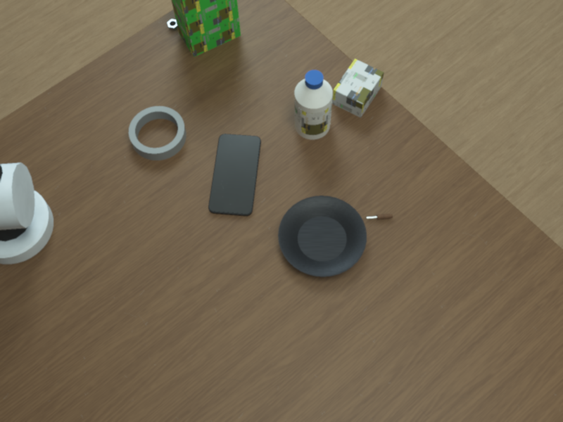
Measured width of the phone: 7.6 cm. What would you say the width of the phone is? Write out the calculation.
Real span ≈ 7.6 cm, as given
There's nothing to calculate: the width is 7.6 cm.
